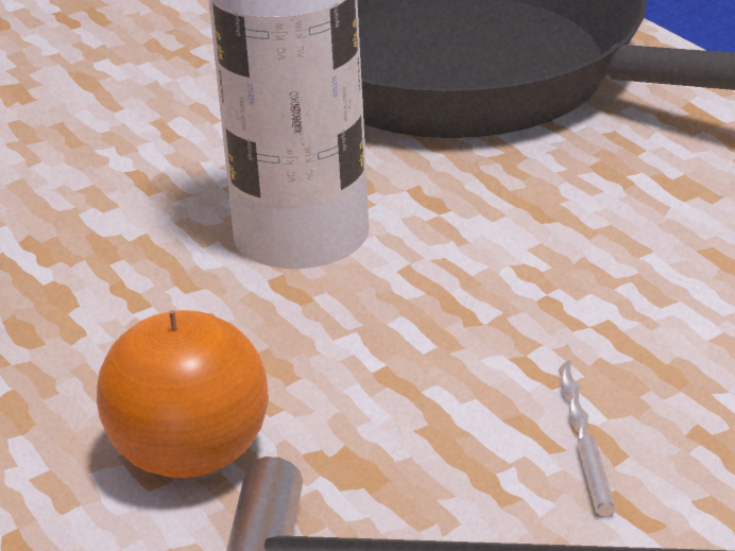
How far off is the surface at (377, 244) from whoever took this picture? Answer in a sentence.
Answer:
The z-distance from the camera to the surface at (377, 244) is 97.1 centimetres.
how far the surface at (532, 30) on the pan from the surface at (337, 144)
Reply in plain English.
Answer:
Straight-line distance, the surface at (532, 30) on the pan to the surface at (337, 144): 29.6 centimetres.
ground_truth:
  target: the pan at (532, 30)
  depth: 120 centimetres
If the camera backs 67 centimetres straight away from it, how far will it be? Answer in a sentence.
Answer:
It works out to 187 centimetres.
